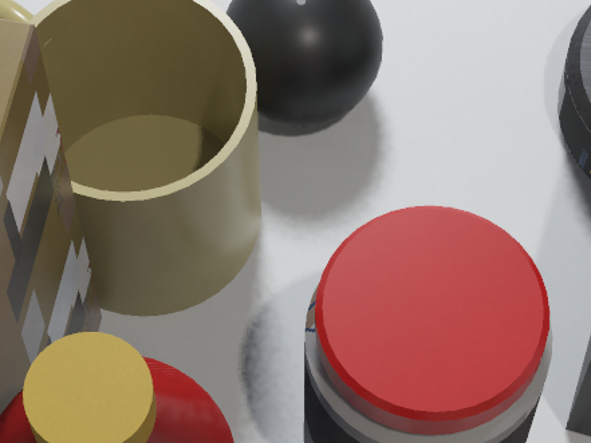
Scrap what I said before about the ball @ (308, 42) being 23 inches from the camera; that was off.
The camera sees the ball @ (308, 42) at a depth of 26 inches.
